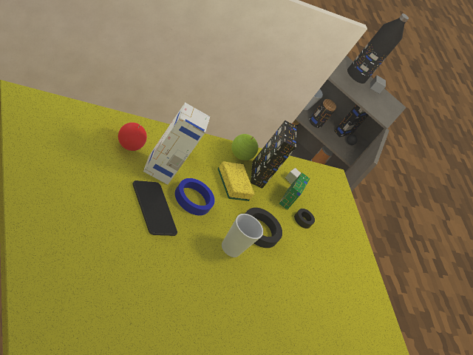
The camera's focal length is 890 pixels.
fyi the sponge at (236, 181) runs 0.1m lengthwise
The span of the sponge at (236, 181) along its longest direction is 0.1m.
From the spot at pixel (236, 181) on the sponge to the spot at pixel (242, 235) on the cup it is 0.2m.
